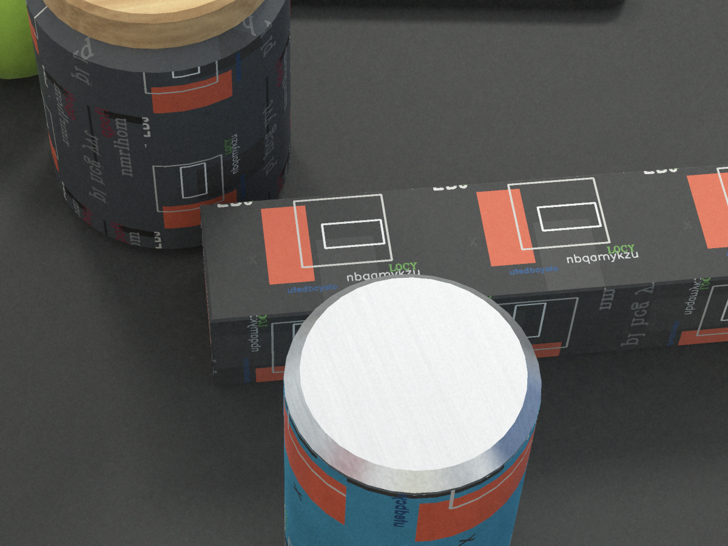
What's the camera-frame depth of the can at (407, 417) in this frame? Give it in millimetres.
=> Around 445 millimeters
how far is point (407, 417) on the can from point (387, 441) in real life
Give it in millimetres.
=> Around 9 millimeters
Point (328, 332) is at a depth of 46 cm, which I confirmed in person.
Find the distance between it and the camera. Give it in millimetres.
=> 460 millimeters
